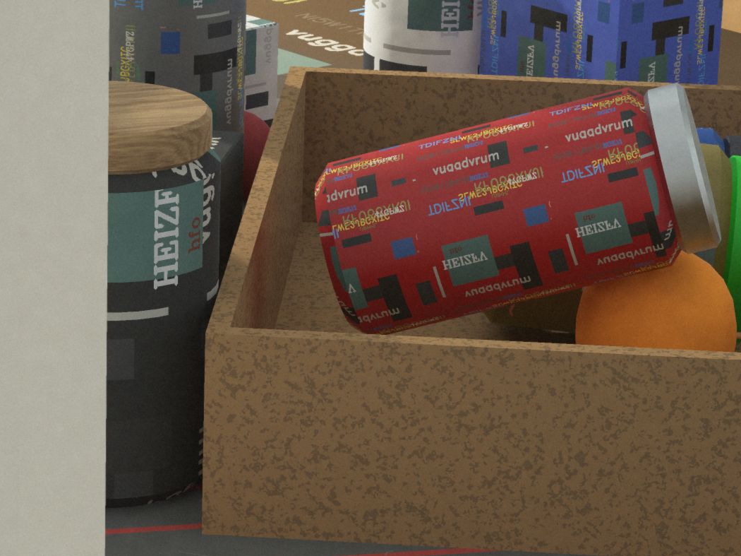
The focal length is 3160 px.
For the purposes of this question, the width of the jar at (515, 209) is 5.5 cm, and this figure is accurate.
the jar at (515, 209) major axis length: 11.7 cm
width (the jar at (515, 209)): 5.5 cm
